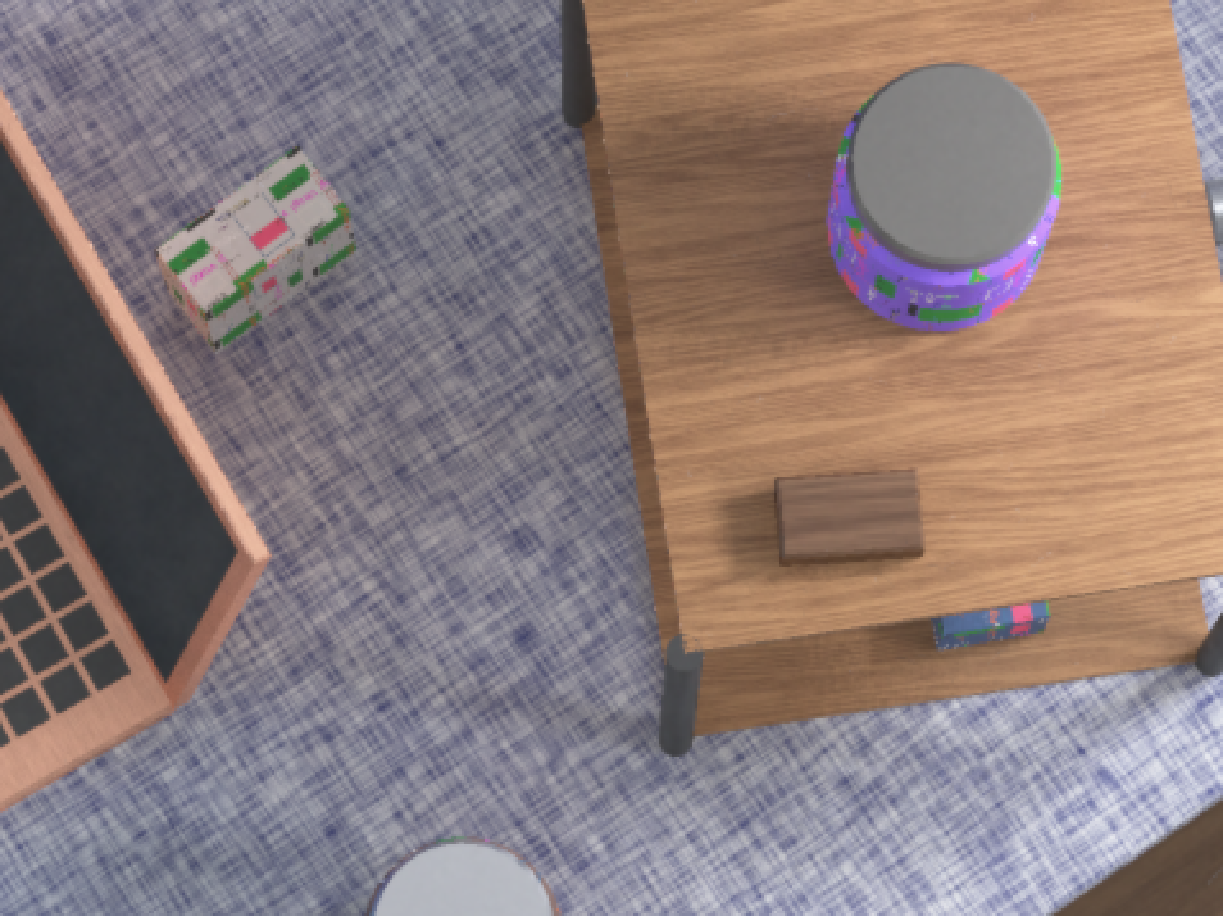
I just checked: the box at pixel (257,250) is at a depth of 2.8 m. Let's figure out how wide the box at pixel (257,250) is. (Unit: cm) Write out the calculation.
Depth ≈ 280.0 cm (as stated)
Edge pixels: (179, 306), (334, 192)
Span in pixels = √((334 − 179)² + (306 − 192)²) = 192 px
Focal length ≈ 5220 px
Real span = depth × span in pixels / focal length = 280.0 × 192 / 5220 = 10.3 cm
